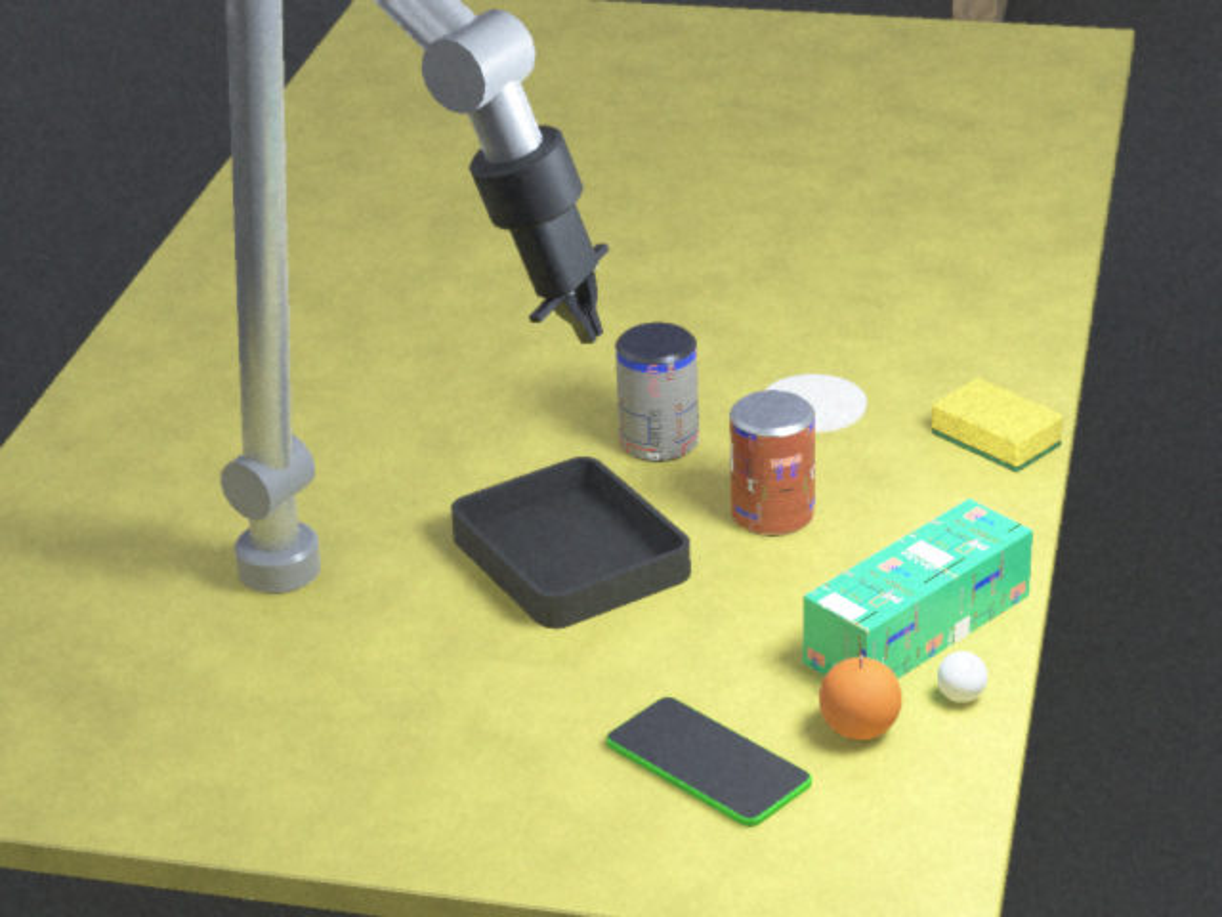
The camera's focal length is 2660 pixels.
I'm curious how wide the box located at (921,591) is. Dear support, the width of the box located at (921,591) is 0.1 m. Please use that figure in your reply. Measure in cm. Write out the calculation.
True span ~ 10.0 cm (from the question)
No estimate is needed, so the answer is 10.0 cm.
